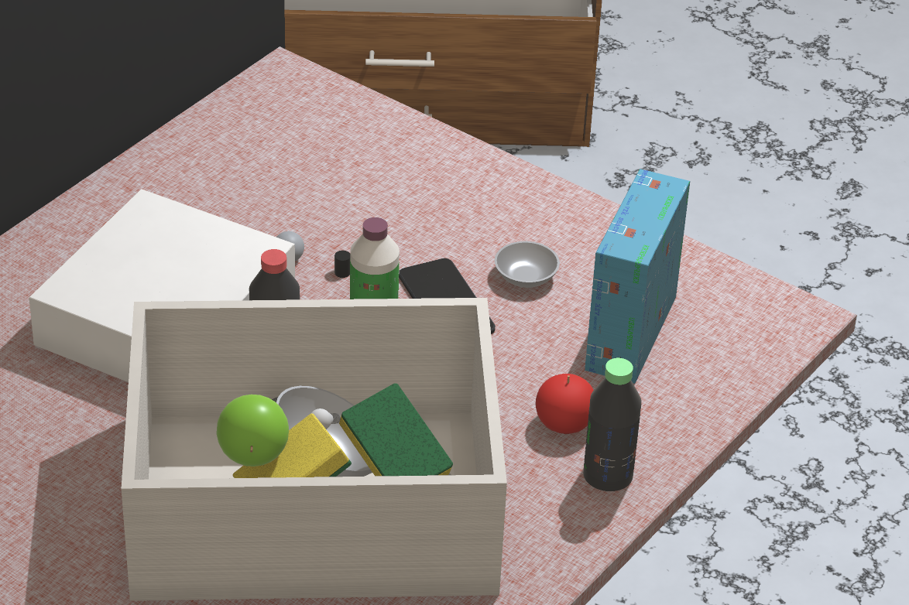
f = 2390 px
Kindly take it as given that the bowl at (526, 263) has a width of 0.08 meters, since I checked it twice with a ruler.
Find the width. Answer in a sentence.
The stated value is 0.08 meters.
